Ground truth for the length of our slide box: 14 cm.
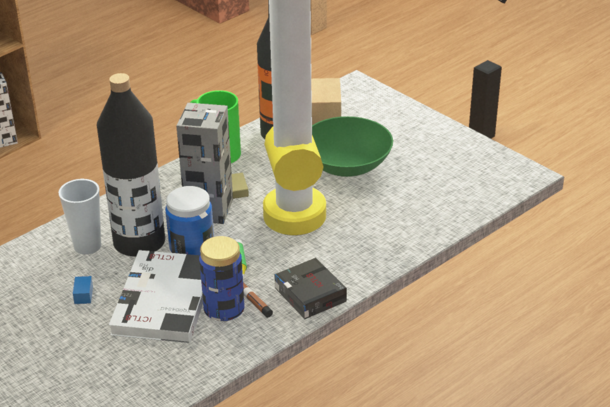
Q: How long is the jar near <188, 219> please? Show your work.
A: Distance ≈ 196.1 cm
Opposite edges: (186, 186), (192, 254)
Span in pixels = sqrt((192 - 186)^2 + (254 - 186)^2) = 68 px
Focal length ≈ 1220 px
Real span = distance * span in pixels / focal length = 196.1 * 68 / 1220 = 10.9 cm
